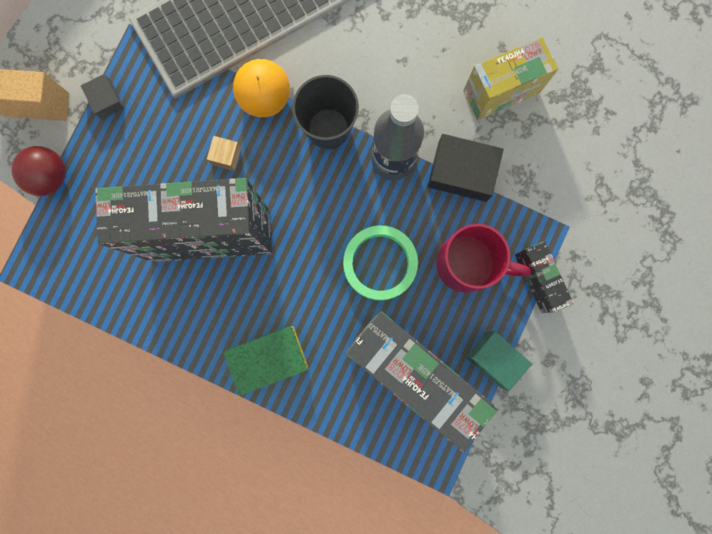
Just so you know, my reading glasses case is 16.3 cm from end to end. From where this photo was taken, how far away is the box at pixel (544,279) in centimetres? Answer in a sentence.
The camera sees the box at pixel (544,279) at a depth of 91.1 cm.
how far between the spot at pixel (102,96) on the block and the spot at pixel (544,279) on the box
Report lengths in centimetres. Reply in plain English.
Straight-line distance, the spot at pixel (102,96) on the block to the spot at pixel (544,279) on the box: 63.7 cm.
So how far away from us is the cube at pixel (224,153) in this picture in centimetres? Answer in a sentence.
In camera coordinates, the cube at pixel (224,153) has a depth of 95.7 cm.
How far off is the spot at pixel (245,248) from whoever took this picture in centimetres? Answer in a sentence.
Seen from the camera, the spot at pixel (245,248) lies at a depth of 89.4 cm.
